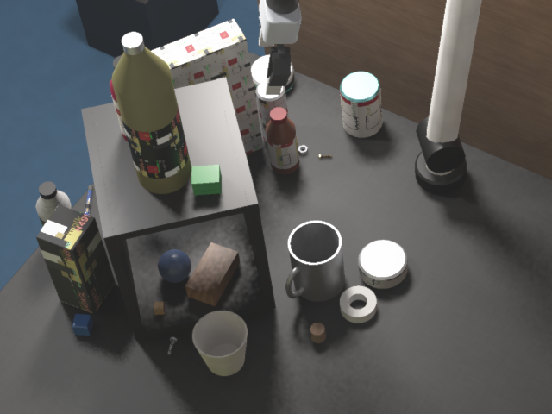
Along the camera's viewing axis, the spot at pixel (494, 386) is 2.49 meters out.
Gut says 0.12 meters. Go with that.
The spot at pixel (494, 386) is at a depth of 2.49 meters.
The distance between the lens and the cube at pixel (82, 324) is 2.6 meters.
